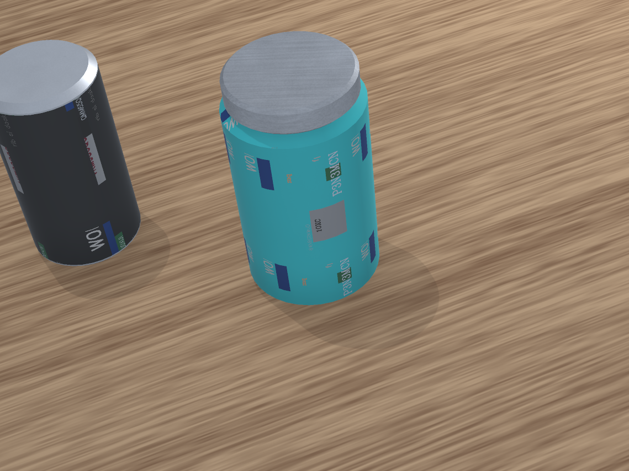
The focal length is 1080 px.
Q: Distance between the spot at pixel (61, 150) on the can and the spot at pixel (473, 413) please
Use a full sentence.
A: The segment joining the spot at pixel (61, 150) on the can and the spot at pixel (473, 413) has a length of 25.8 cm.
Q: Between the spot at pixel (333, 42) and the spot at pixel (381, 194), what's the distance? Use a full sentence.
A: From the spot at pixel (333, 42) to the spot at pixel (381, 194) it is 14.4 cm.
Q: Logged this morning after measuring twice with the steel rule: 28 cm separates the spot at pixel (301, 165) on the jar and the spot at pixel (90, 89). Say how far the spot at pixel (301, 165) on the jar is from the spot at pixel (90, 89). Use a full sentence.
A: The segment joining the spot at pixel (301, 165) on the jar and the spot at pixel (90, 89) has a length of 28 cm.
